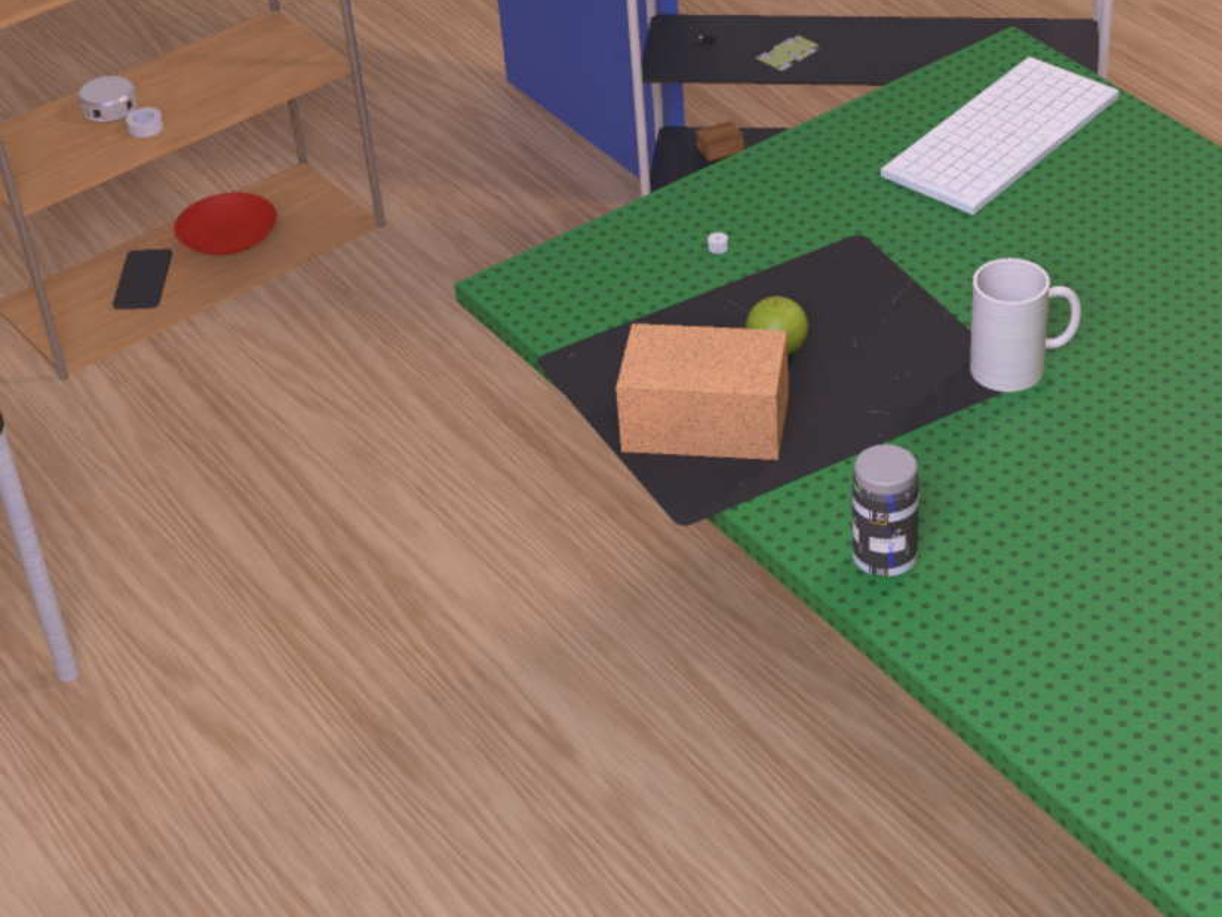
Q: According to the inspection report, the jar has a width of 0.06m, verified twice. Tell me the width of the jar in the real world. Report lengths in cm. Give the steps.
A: Physical span: about 6.0 cm (from the question)
So the width is 6.0 cm.
